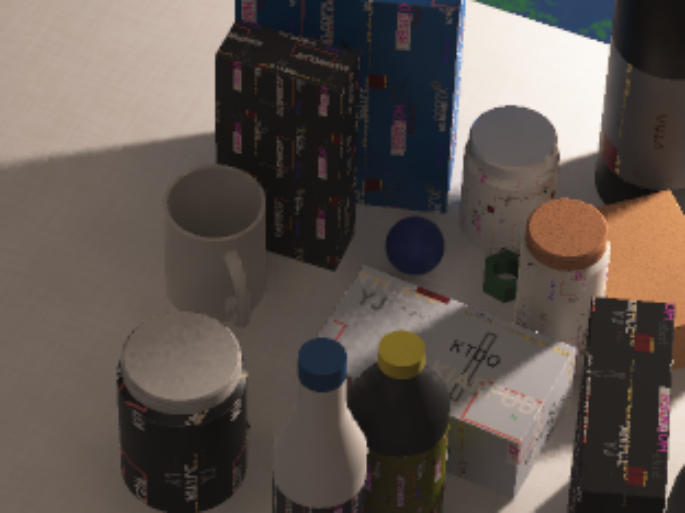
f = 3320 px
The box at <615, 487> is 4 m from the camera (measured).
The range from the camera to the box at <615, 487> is 4 m.
